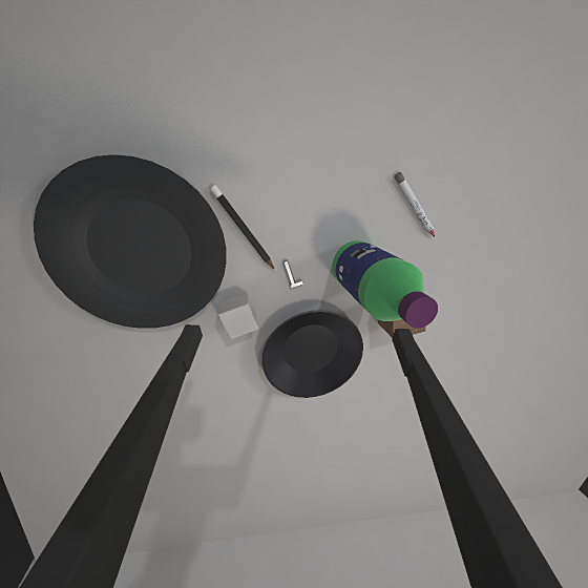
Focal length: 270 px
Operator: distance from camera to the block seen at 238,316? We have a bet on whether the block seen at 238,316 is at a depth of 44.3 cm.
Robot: roughly 32.9 cm
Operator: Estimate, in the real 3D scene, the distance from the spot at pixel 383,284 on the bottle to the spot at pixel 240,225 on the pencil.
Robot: roughly 17.5 cm
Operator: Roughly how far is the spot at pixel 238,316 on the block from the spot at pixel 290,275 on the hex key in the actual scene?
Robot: roughly 8.5 cm
